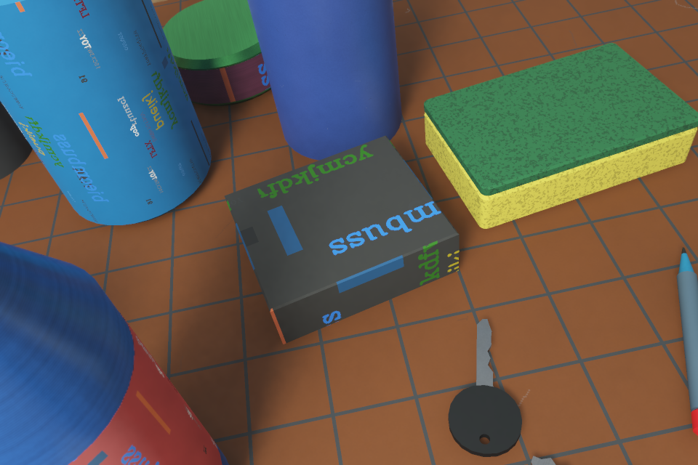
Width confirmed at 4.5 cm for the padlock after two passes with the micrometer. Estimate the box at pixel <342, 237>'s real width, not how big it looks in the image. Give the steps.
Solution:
Distance ≈ 27.5 cm
Endpoints: (254, 270), (432, 198)
Apparent size = √((432 - 254)² + (270 - 198)²) = 192 px
Focal length ≈ 620 px
Actual size = distance × apparent size / focal length = 27.5 × 192 / 620 = 8.5 cm
